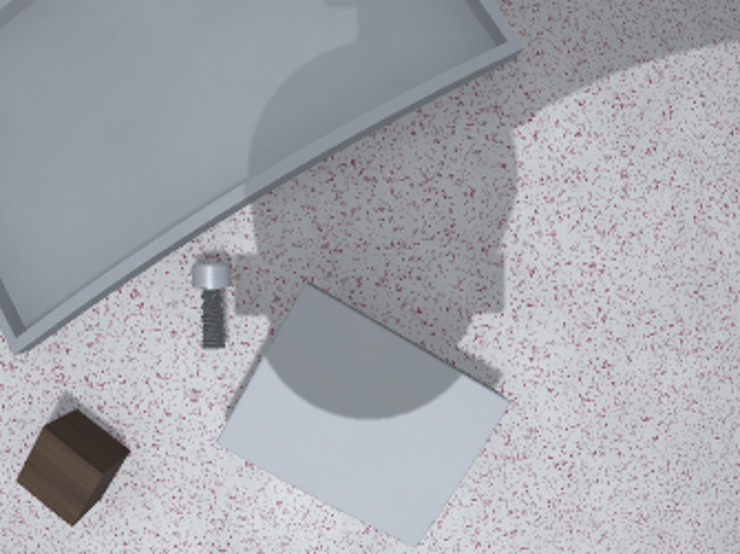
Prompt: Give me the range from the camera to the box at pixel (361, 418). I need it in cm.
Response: 23.6 centimeters

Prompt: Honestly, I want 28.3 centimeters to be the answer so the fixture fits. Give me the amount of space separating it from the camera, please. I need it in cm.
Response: 23.6 centimeters

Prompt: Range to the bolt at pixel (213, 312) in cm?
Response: 24.7 centimeters

